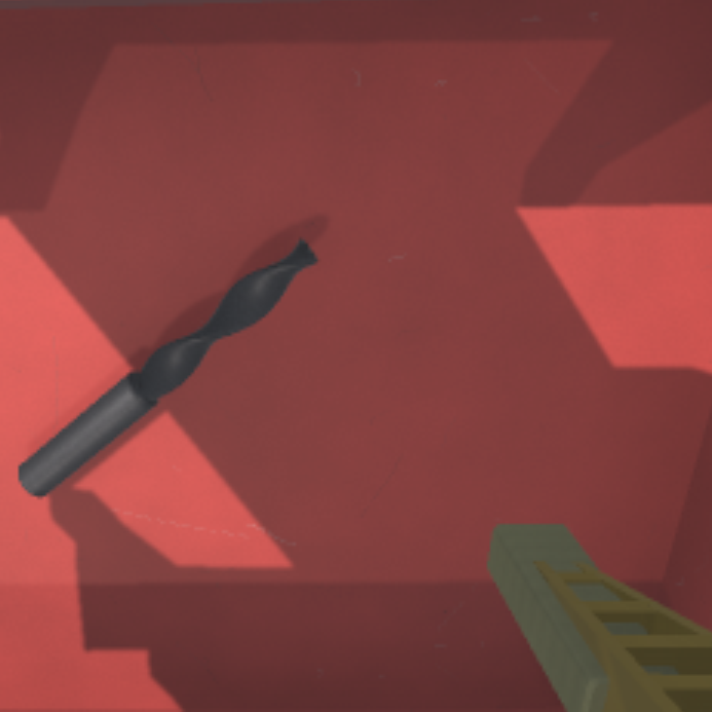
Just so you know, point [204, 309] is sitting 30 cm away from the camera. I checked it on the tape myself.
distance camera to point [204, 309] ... 30 cm
